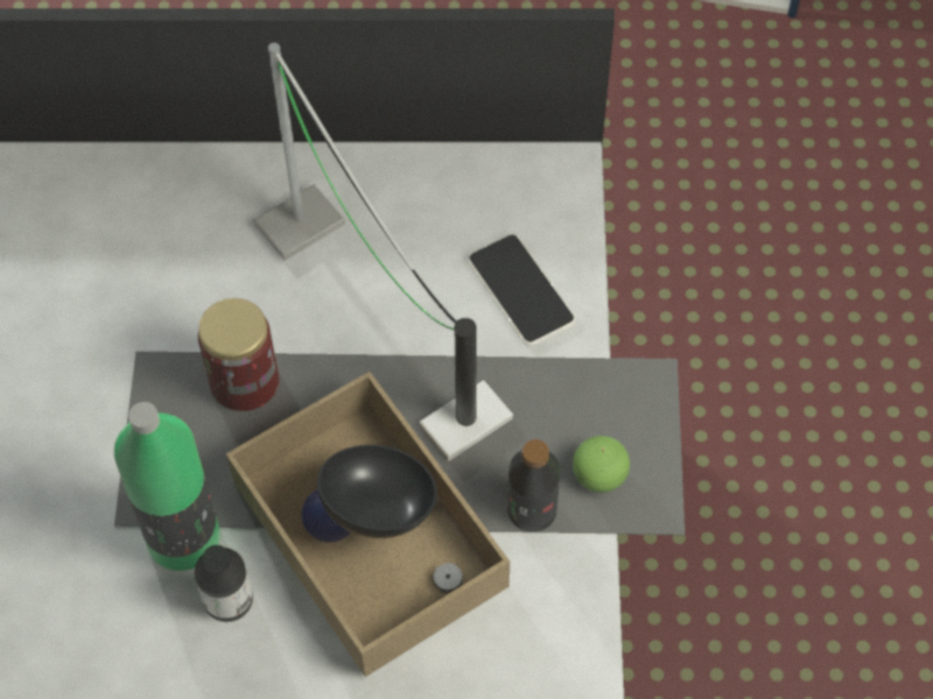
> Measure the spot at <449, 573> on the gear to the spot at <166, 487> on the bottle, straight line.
Measured point to point, the spot at <449, 573> on the gear and the spot at <166, 487> on the bottle are 37 cm apart.
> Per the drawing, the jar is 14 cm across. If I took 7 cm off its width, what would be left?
That would be 7 cm.
